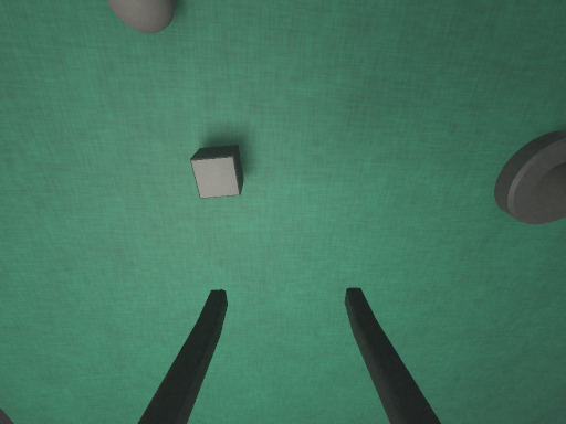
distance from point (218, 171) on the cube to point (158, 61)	3.7 inches
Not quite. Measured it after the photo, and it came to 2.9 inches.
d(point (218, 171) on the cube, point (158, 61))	2.9 inches
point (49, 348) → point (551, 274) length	20.3 inches
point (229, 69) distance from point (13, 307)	11.7 inches
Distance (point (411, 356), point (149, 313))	11.7 inches
